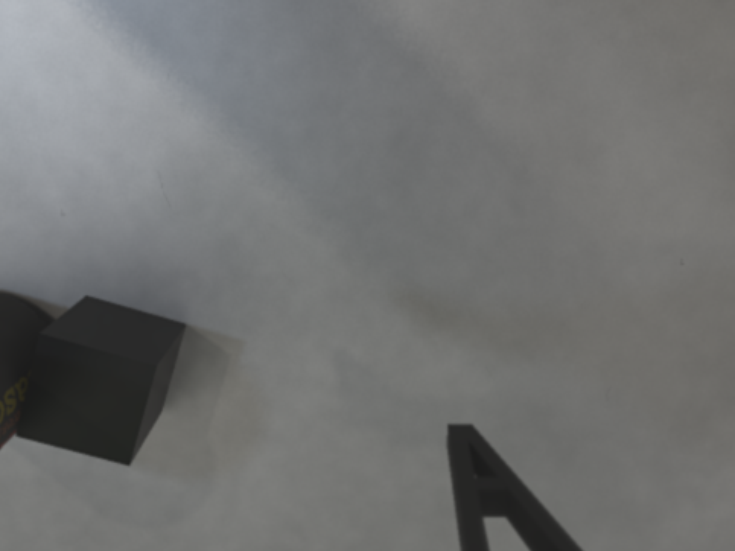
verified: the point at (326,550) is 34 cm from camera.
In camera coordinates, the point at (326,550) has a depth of 34 cm.
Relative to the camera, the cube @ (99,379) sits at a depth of 26.8 cm.
